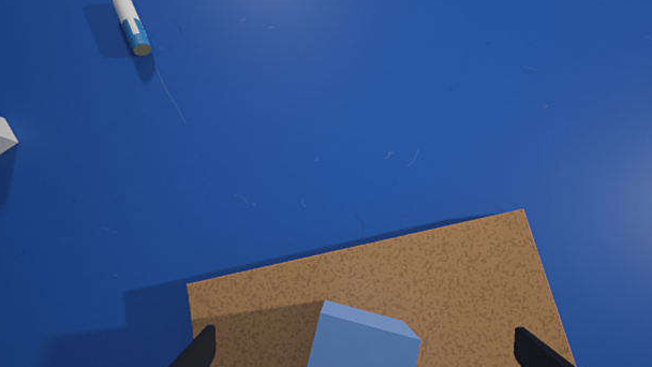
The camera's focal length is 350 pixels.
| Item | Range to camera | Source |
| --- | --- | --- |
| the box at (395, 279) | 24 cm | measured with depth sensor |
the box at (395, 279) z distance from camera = 24 cm
